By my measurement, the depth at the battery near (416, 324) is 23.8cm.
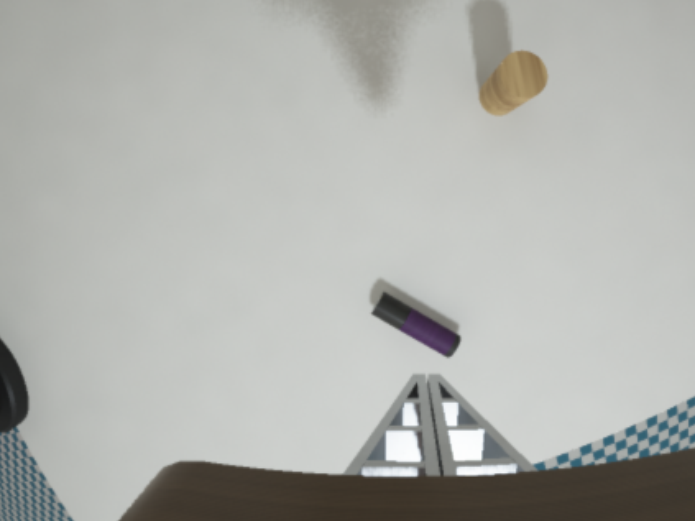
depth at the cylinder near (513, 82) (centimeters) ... 16.9
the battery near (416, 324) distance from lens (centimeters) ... 23.8
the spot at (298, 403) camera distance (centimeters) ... 27.1
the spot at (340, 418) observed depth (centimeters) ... 27
